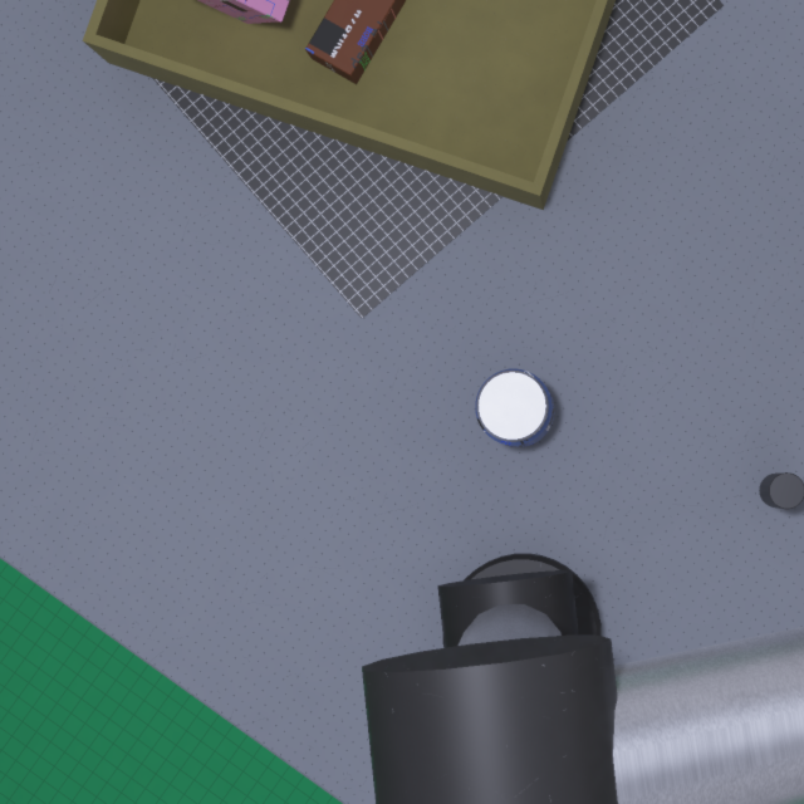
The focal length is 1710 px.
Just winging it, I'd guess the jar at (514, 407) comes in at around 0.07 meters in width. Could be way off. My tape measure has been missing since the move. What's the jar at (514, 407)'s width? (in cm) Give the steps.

Distance: about 137.1 cm
Edges: (479, 390), (550, 425)
Apparent size = sqrt((550 - 479)^2 + (425 - 390)^2) = 79 px
True size = distance * apparent size / focal length = 137.1 * 79 / 1710 = 6.3 cm
